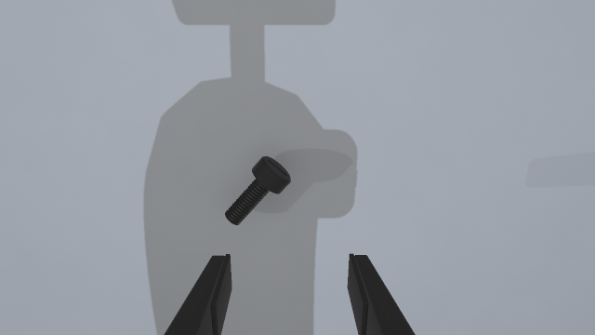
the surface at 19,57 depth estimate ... 17.6 cm
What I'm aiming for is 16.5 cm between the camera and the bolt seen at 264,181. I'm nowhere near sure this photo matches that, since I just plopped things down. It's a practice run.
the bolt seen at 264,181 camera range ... 17.8 cm
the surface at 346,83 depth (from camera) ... 18.1 cm
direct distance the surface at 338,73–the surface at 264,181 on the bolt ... 6.3 cm
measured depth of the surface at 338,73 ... 17.9 cm
